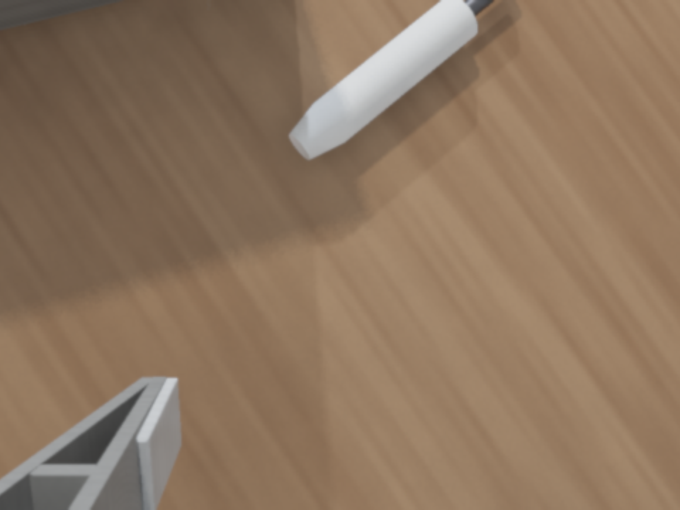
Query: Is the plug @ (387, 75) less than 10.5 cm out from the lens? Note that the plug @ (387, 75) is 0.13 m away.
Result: No
